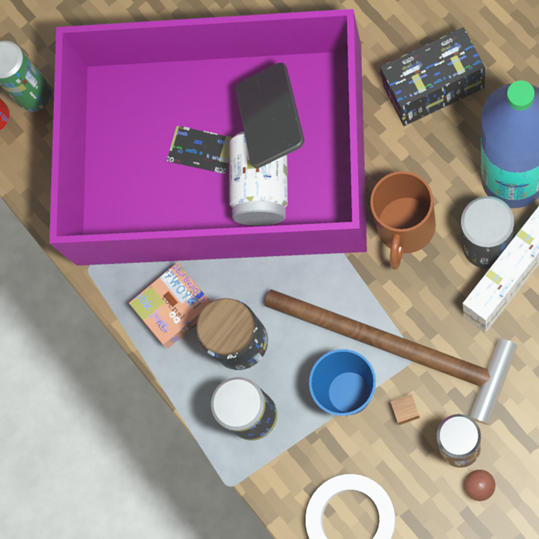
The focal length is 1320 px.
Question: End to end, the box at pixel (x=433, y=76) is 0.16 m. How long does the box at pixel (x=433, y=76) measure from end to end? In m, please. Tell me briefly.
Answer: Based on your figure, 0.16 m.

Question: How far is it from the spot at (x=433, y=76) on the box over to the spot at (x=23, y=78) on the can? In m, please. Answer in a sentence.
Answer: I get 0.66 m.

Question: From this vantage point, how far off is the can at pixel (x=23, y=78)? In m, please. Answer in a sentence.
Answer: The camera is 2.13 m from the can at pixel (x=23, y=78).

